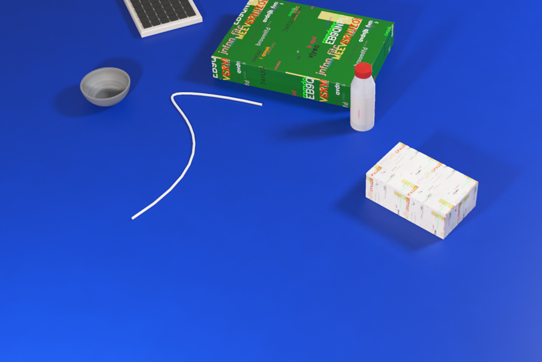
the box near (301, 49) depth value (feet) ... 6.9
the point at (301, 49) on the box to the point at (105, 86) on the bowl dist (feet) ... 1.3
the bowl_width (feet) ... 0.3
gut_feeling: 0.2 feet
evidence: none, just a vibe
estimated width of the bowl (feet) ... 0.3
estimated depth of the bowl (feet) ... 7
